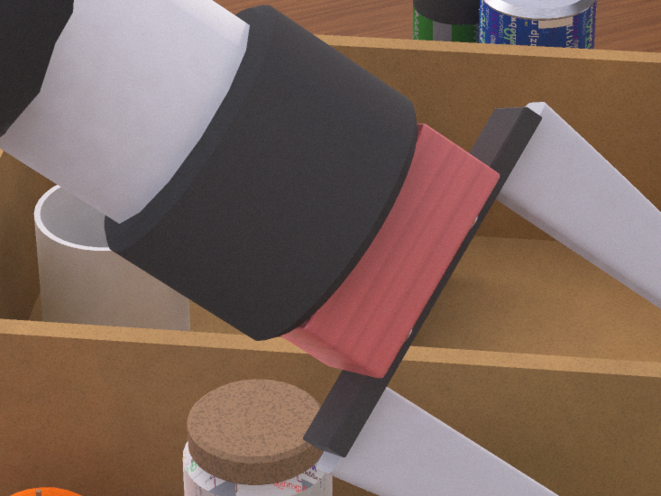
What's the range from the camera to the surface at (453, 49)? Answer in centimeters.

Measured from the camera, the surface at (453, 49) is 138 cm away.

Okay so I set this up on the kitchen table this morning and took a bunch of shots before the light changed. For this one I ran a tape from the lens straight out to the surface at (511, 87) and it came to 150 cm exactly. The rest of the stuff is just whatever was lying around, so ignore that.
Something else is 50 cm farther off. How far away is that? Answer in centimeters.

It works out to 200 cm.

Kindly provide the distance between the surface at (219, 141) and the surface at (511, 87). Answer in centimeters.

Between the surface at (219, 141) and the surface at (511, 87), the distance is 84.3 cm.

